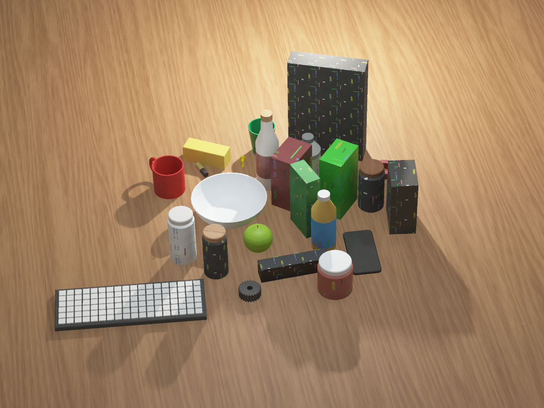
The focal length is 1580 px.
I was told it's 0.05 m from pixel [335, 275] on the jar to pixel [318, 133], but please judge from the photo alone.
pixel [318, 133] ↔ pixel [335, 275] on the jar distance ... 0.54 m
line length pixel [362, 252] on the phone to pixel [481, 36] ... 0.99 m
